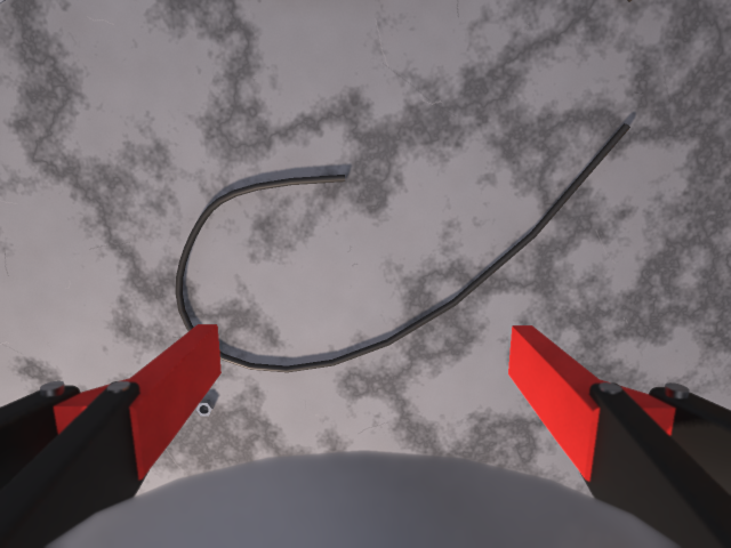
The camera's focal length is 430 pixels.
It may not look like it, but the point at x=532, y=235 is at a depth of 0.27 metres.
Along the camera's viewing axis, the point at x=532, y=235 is 0.27 metres out.
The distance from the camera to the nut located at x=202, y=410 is 0.3 metres.
